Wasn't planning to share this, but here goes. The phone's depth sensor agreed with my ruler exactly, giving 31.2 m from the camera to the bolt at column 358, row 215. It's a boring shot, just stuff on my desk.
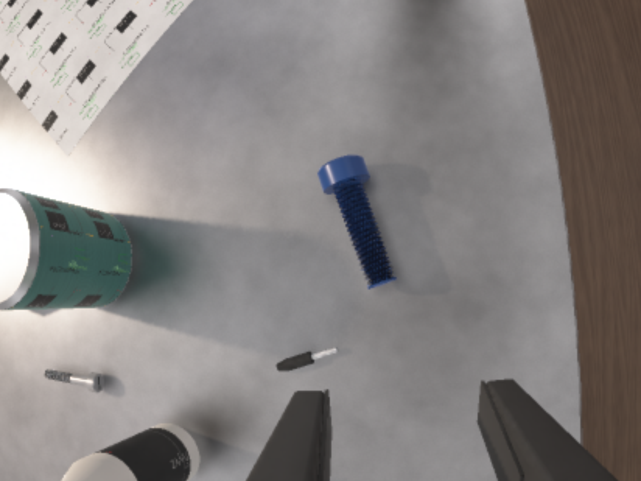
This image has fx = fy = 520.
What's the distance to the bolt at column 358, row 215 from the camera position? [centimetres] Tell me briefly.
About 31.2 cm, going by the photo. Is 31.2 m a typo?
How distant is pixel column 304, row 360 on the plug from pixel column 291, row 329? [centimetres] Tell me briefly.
Around 2.4 cm, point to point.
